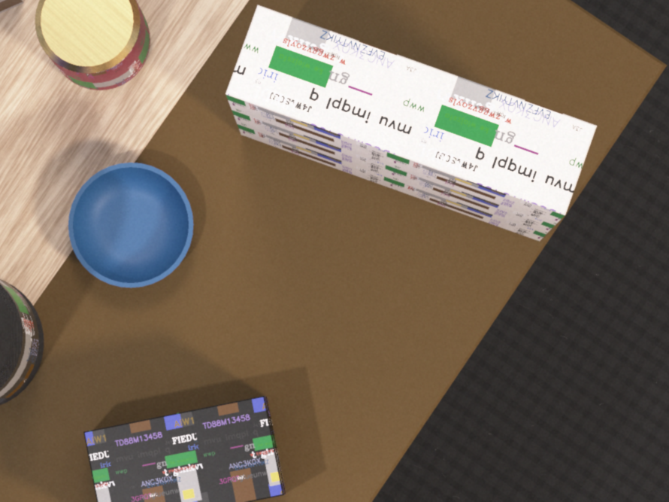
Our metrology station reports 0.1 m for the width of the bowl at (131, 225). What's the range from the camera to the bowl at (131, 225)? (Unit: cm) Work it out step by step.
Real size ≈ 10.0 cm (from the question)
Opposite edges: (68, 225), (192, 225)
Size in pixels = 192 - 68 = 124 px
Focal length ≈ 3630 px
Distance = focal length * real size / size in pixels = 3630 * 10.0 / 124 = 292.7 cm
